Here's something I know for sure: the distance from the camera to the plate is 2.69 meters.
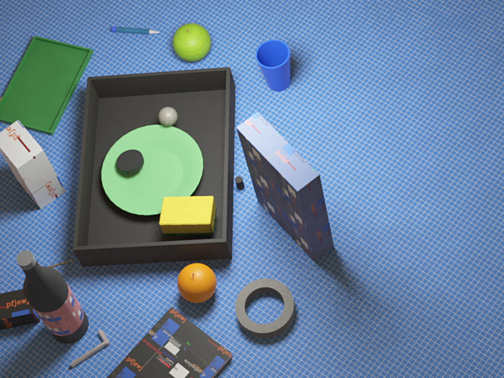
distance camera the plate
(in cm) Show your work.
Depth = 269.0 cm (from the question)
No estimate is needed, so the answer is 269.0 cm.
